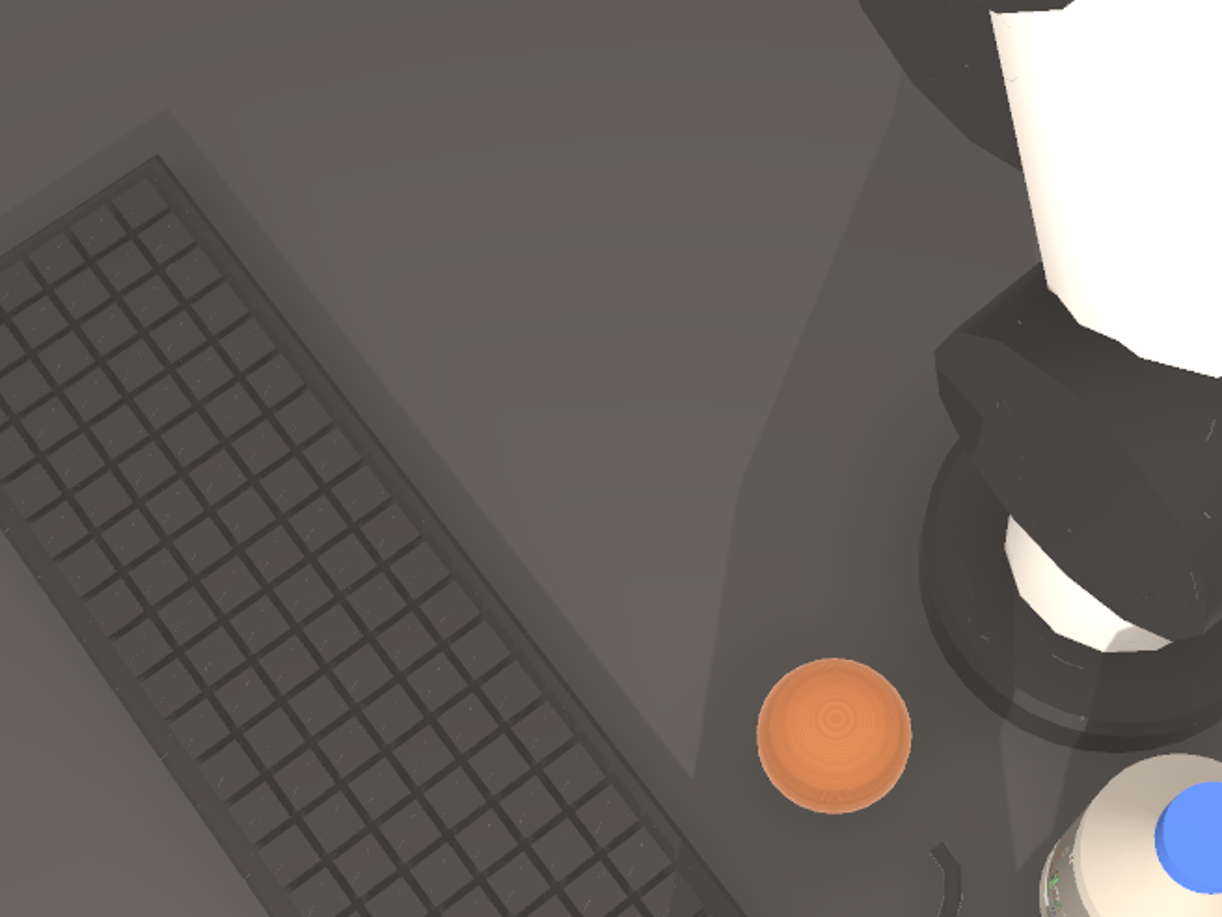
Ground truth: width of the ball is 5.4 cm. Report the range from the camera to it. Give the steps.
Real span = 5.4 cm (from the question)
Edges: (779, 681), (887, 789)
Span in the image = √((887 − 779)² + (789 − 681)²) = 153 px
Focal length ≈ 1910 px
Distance from the camera = focal length × real span ÷ span in the image = 1910 × 5.4 ÷ 153 = 67.4 cm
